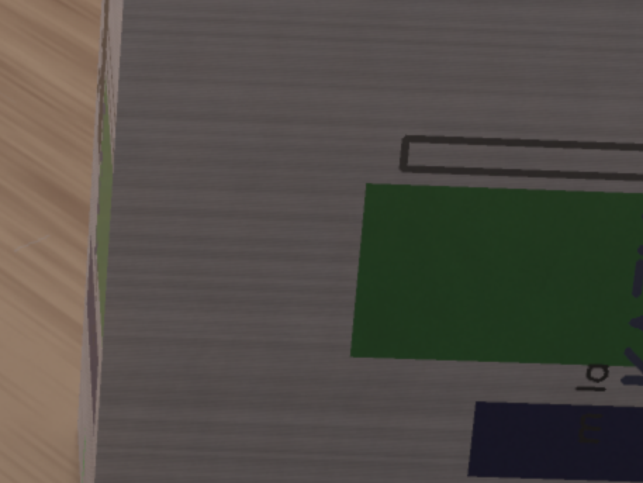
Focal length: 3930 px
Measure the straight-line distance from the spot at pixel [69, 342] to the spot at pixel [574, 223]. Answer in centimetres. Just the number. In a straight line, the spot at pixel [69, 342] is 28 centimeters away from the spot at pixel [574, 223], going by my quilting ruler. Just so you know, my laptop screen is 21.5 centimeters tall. 28
